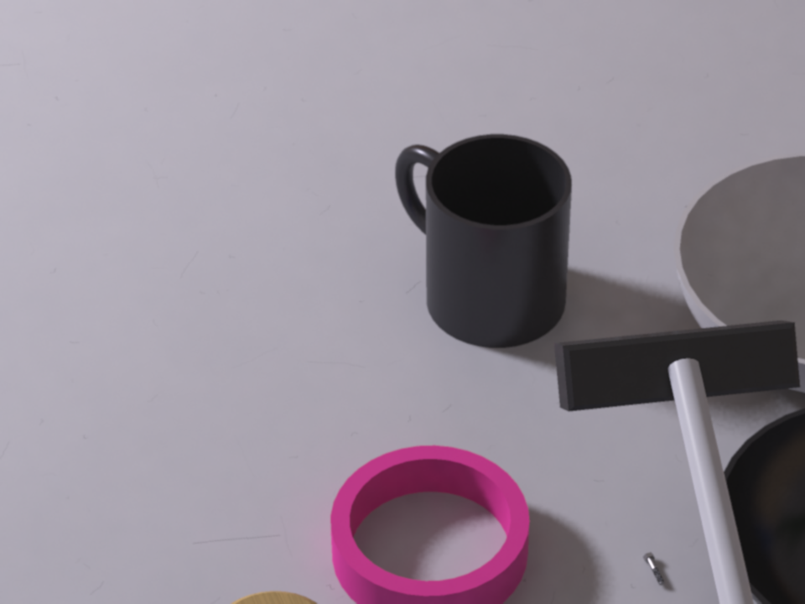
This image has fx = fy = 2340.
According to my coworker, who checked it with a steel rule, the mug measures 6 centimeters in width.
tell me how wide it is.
6 centimeters
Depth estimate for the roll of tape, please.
About 92.6 centimeters
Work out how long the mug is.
About 9 centimeters
